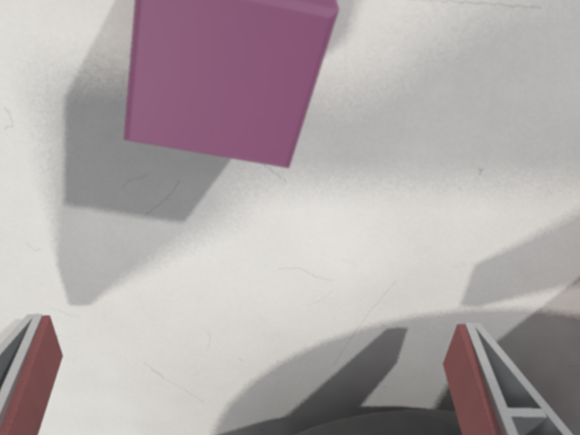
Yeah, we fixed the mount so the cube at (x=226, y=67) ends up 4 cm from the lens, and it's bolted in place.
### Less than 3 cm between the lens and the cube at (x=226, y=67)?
No

